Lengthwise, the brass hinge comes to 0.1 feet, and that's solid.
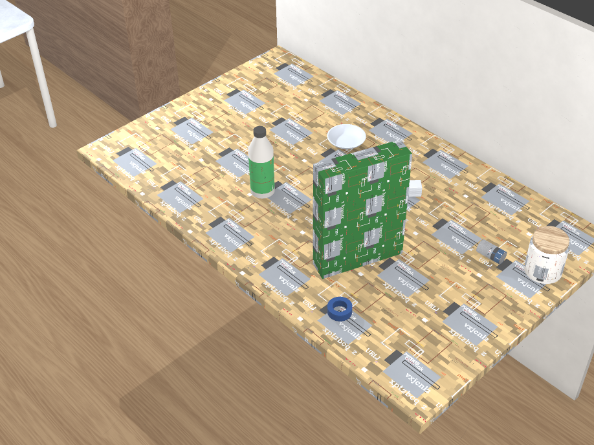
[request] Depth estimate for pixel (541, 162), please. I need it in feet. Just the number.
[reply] 7.1
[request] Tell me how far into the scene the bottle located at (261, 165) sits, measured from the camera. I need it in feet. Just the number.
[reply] 7
